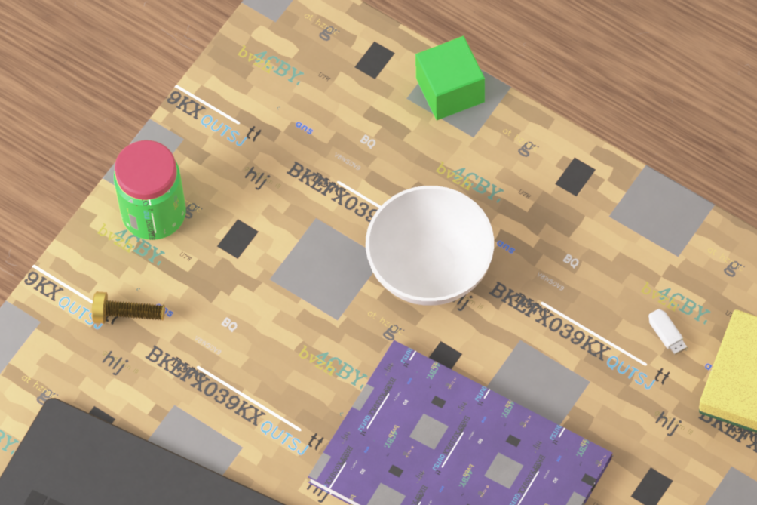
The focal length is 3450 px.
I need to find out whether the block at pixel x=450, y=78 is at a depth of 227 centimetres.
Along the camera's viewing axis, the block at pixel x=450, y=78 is 336 centimetres out.
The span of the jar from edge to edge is 6 centimetres.
